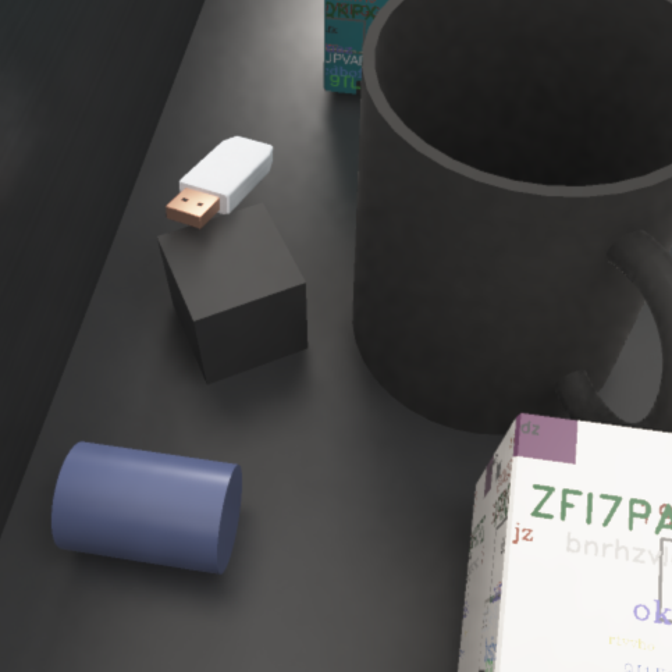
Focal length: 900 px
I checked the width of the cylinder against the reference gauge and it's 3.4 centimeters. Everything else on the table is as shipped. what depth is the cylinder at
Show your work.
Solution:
Physical size ≈ 3.4 cm (given)
Opposite edges: (138, 559), (155, 452)
Size in pixels = √((155 − 138)² + (559 − 452)²) = 108 px
Depth = focal length × physical size ÷ size in pixels = 900 × 3.4 ÷ 108 = 28.3 cm
